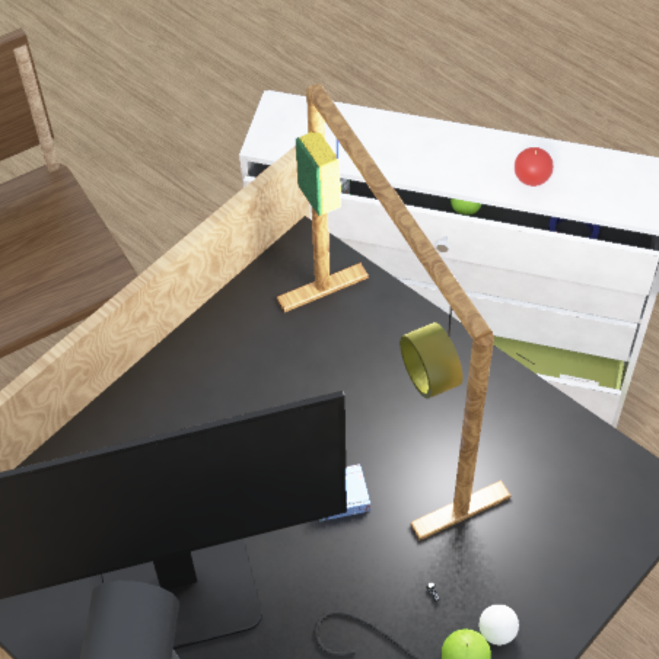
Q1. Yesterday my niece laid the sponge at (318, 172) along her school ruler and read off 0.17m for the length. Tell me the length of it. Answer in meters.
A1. 0.17m

